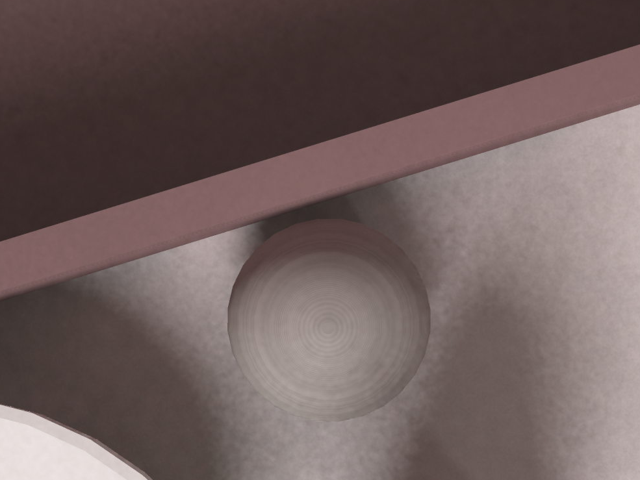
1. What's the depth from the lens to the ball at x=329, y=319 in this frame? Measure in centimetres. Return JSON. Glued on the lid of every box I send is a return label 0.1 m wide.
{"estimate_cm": 26.1}
